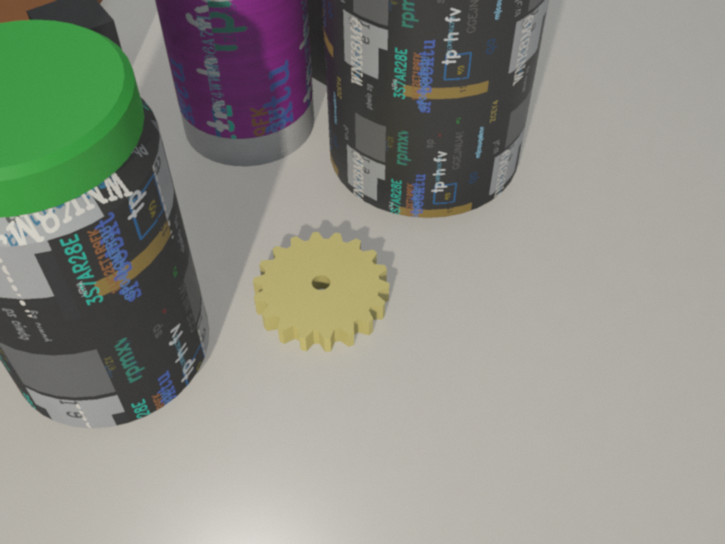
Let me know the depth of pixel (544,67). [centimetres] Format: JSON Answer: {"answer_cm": 38.2}
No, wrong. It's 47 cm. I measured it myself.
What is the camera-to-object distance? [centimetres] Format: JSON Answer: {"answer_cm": 47}
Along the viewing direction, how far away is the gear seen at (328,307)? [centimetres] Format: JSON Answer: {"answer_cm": 35.3}
